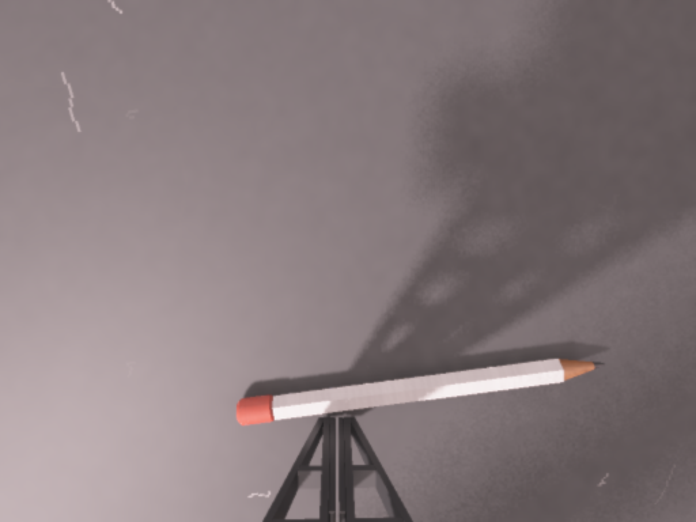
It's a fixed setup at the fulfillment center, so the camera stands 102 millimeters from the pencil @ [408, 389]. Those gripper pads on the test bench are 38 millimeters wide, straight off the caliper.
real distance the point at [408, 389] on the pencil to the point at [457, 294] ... 23 millimeters
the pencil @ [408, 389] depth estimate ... 102 millimeters
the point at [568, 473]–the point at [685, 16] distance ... 101 millimeters
